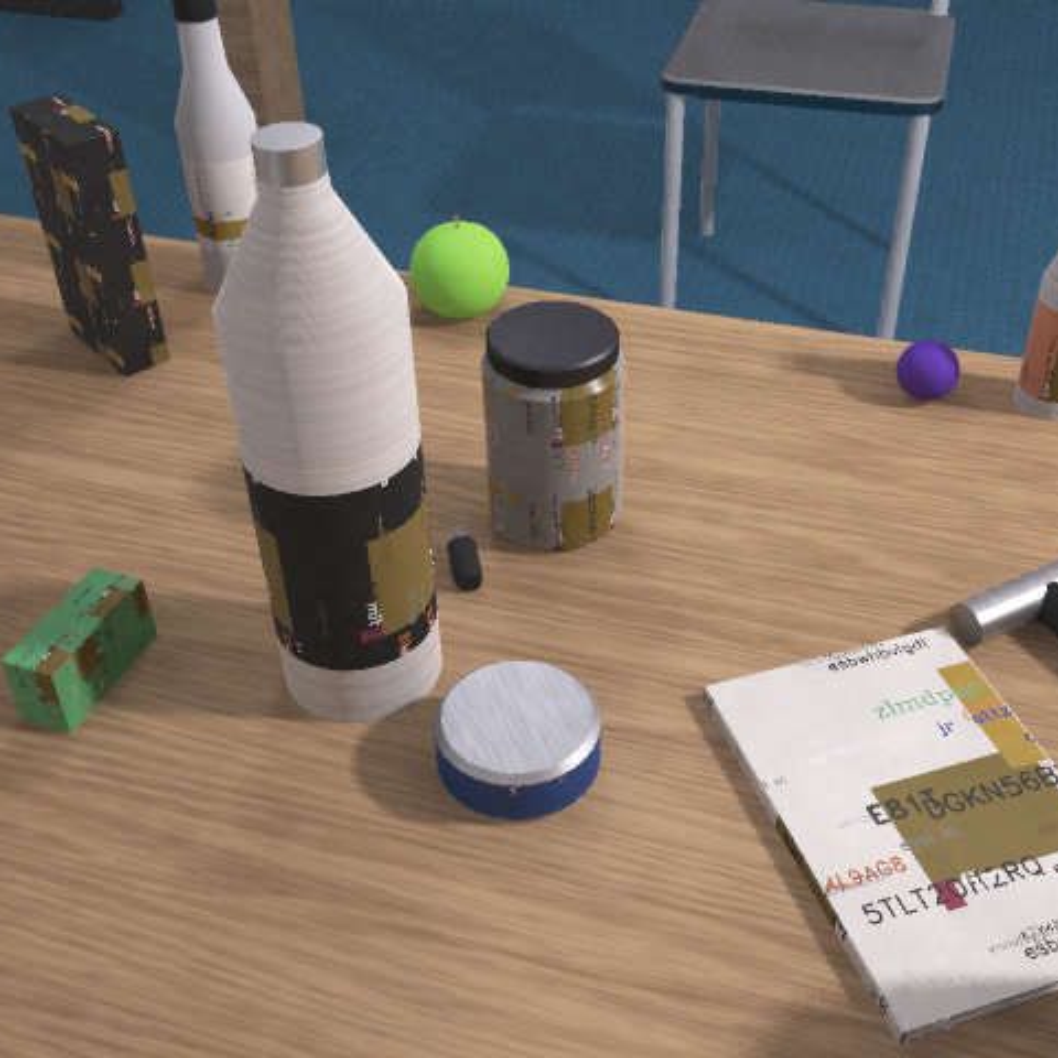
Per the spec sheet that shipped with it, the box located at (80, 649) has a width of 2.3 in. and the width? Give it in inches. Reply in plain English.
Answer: 2.3 in wide.
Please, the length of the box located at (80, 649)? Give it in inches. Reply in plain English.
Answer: It's 4.1 in long.
